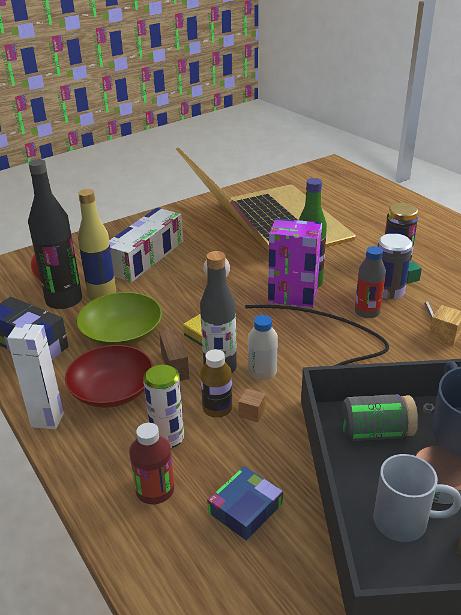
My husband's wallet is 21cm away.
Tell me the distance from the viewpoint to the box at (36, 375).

Roughly 101.6cm.

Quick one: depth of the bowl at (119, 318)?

That's 132cm.

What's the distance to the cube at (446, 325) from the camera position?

About 122.2cm.

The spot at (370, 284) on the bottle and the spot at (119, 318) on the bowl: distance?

It's about 49.3cm.

